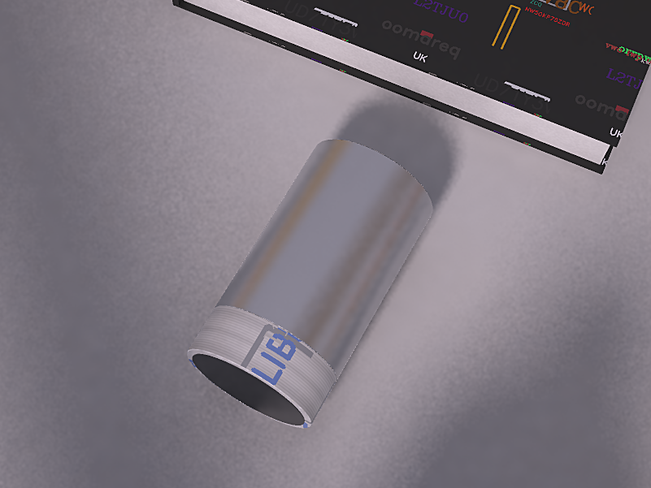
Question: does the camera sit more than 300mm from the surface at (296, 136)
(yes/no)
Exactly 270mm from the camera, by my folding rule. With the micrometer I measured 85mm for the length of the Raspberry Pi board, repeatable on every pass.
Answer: No

